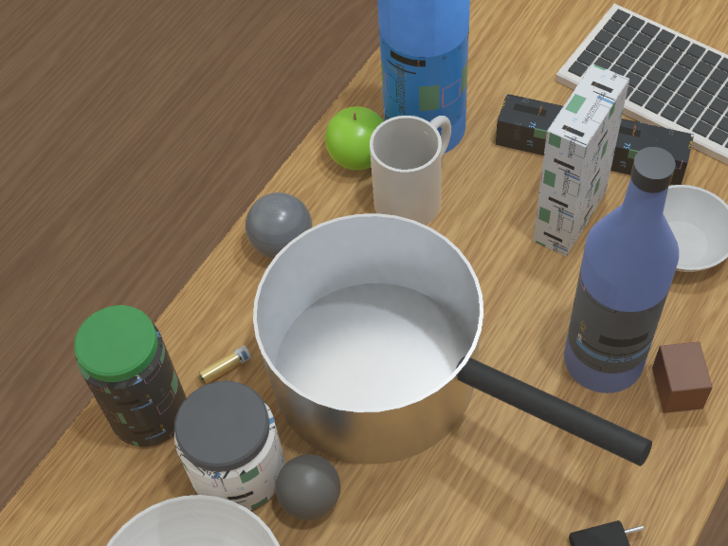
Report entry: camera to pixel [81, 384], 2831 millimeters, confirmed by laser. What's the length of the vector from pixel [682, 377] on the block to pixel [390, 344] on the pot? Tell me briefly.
375 millimeters
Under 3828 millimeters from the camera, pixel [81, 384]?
yep
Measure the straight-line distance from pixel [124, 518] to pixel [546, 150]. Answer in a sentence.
I get 687 millimeters.
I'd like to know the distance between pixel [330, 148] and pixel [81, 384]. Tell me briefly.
Straight line: 1417 millimeters.
